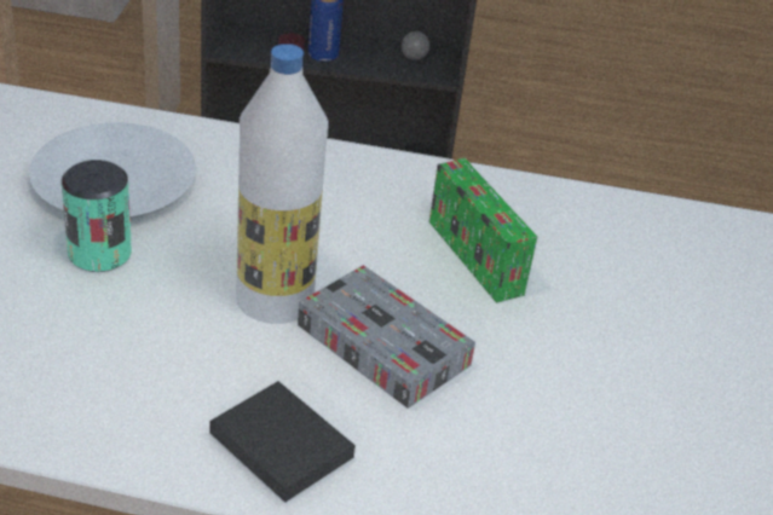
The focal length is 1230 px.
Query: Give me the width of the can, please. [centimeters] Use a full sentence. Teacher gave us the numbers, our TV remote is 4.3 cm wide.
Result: Edge to edge, the can spans 7 cm.
